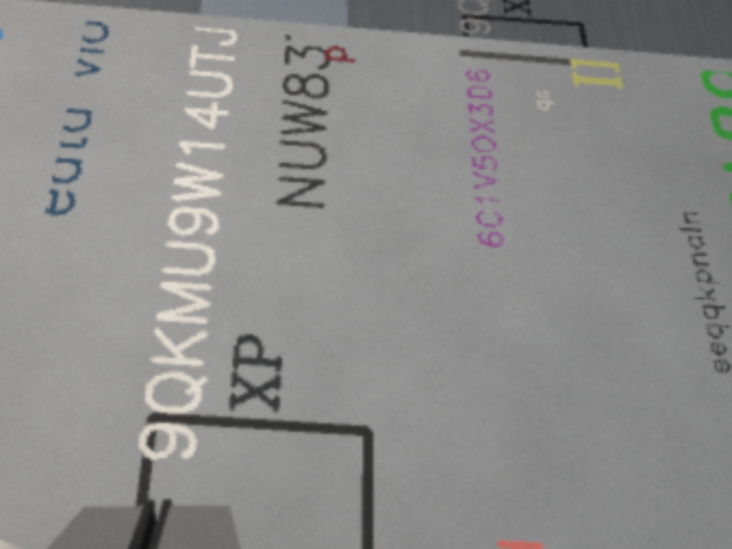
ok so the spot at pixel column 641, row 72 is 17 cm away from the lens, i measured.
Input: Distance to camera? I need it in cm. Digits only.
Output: 17
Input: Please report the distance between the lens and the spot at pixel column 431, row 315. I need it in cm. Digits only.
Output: 13.6
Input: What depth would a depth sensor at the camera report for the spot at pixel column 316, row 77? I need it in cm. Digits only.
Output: 15.8
